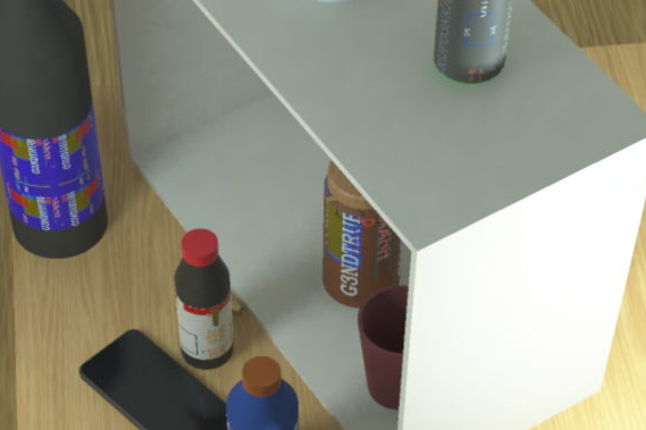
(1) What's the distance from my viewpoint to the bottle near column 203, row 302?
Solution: Roughly 1.49 m
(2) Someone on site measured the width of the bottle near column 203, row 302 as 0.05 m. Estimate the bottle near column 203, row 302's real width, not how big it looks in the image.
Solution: 0.05 m
